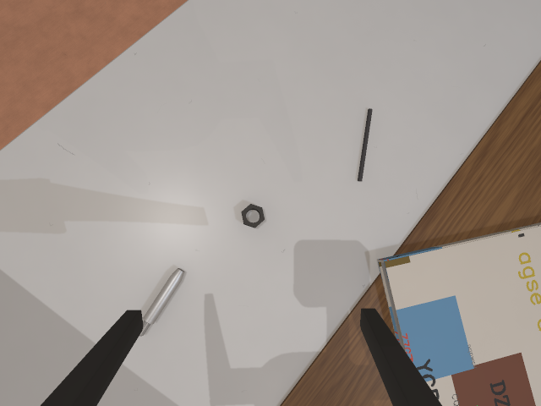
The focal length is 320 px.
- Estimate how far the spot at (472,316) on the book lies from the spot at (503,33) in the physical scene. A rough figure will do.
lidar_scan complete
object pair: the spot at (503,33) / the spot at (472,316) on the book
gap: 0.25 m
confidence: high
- 0.25 m
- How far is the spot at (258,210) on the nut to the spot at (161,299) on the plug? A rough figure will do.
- approximately 0.09 m
